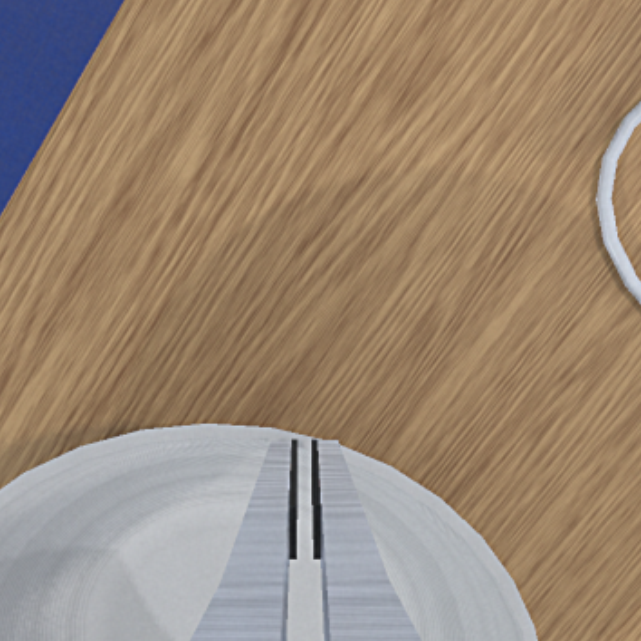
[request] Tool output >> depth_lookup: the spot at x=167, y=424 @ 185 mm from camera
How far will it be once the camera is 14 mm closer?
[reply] It works out to 171 mm.
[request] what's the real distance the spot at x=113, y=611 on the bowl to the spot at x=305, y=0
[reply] A straight line from the spot at x=113, y=611 on the bowl to the spot at x=305, y=0 would be 171 mm long.
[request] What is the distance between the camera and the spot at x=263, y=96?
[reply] The camera depth at the spot at x=263, y=96 is 169 mm.
